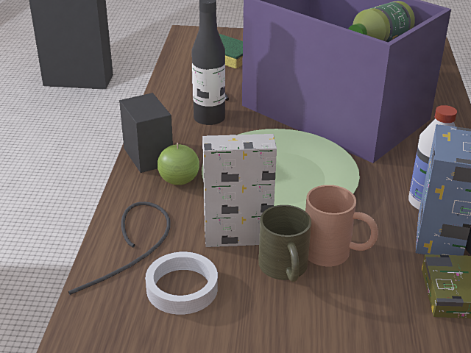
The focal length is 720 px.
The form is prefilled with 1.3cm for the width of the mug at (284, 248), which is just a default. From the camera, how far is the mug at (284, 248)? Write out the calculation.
Real span ≈ 6.8 cm
Edge pixels: (259, 240), (308, 245)
Span in the image = √((308 − 259)² + (245 − 240)²) = 49 px
Depth = focal length × real span ÷ span in the image = 720 × 6.8 ÷ 49 = 99.9 cm
